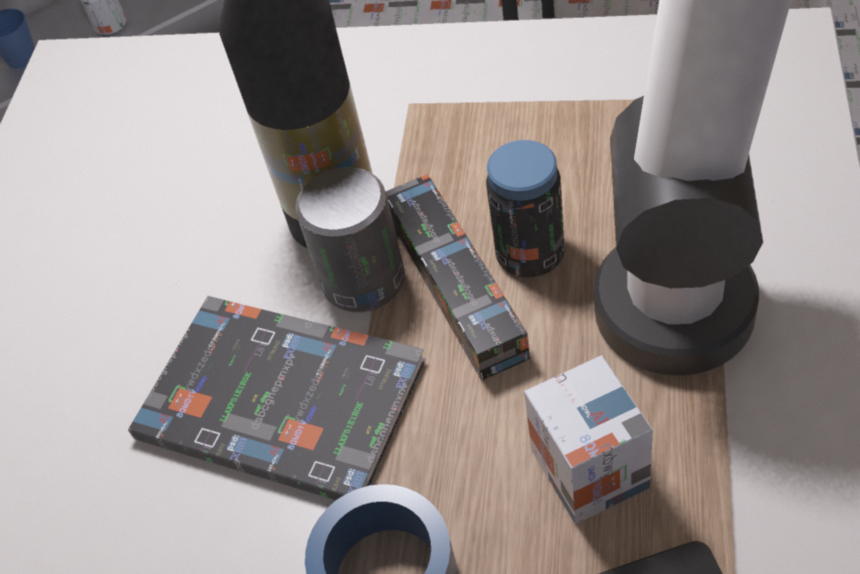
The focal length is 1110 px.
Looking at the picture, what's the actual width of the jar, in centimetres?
5.8 cm.
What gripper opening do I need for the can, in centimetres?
7.1 cm.
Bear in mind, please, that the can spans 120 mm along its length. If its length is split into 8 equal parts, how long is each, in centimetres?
1.5 cm.
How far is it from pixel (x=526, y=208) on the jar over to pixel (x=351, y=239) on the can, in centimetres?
13.6 cm.
